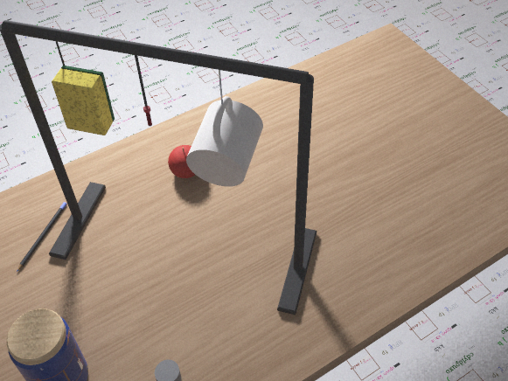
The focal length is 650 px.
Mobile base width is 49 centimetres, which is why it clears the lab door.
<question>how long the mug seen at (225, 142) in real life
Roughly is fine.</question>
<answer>The overall length of the mug seen at (225, 142) works out to 12 centimetres.</answer>
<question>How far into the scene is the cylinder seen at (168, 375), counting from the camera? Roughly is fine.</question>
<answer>The z-distance from the camera to the cylinder seen at (168, 375) is 93 centimetres.</answer>
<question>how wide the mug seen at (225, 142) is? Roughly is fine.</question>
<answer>The width of the mug seen at (225, 142) is 8 centimetres.</answer>
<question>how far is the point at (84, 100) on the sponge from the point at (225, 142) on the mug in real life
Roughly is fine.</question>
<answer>Going straight from the point at (225, 142) on the mug to the point at (84, 100) on the sponge covers 19 centimetres.</answer>
